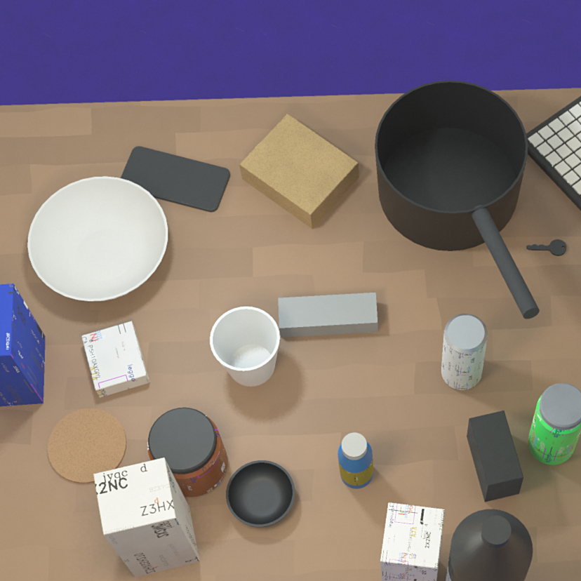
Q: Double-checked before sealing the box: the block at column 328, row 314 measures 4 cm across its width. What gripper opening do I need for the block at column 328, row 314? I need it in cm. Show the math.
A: True size ~ 4.0 cm (from the question)
So the width is 4.0 cm.
